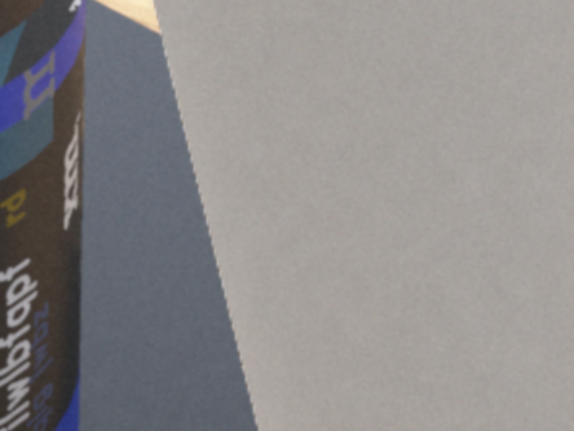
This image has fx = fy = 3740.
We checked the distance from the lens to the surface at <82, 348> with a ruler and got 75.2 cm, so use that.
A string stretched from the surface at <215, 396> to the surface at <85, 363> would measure 2.7 cm.
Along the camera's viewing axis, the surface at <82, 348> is 75.2 cm out.
